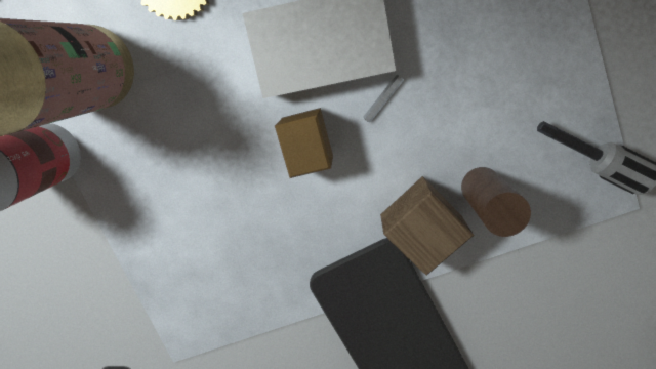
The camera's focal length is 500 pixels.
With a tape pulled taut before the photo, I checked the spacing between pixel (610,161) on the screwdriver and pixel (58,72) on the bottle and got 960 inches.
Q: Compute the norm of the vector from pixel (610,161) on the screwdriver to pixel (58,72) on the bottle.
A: I think there's been a mix-up: it looks like 13 inches, not 960 inches.
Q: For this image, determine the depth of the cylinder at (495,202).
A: 11.6 inches.
